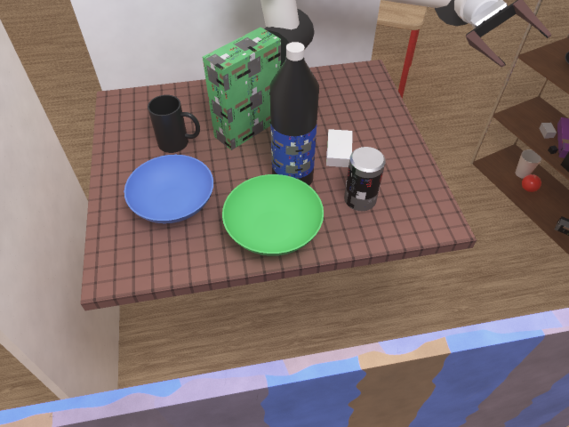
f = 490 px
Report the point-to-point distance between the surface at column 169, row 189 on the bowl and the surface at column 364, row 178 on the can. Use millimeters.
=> about 403 mm
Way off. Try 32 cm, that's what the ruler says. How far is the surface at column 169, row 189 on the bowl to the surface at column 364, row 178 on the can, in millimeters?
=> 320 mm
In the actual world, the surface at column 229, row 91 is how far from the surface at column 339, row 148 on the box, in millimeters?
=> about 209 mm
